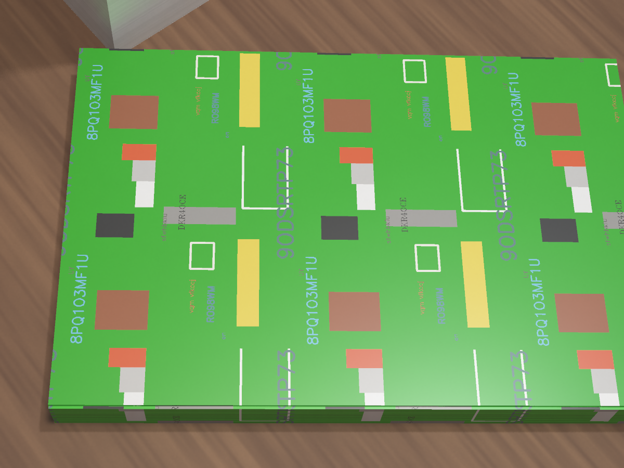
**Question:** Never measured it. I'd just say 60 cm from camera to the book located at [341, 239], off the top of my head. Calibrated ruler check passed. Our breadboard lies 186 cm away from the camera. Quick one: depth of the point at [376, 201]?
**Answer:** Around 41.9 cm

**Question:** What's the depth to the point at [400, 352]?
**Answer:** Around 39.3 cm

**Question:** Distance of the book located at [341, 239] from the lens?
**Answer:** Around 41.1 cm

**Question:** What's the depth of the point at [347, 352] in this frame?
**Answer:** Around 39.2 cm

